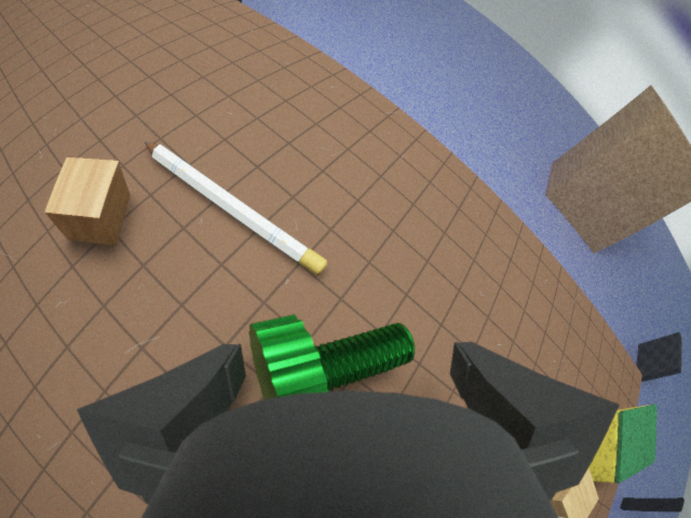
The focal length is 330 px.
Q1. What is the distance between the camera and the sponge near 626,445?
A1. It's roughly 16 centimetres from the lens.

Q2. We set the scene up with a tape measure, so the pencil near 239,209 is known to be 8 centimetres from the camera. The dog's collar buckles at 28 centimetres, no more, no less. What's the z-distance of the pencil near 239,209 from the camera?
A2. The stated value is 8 centimetres.

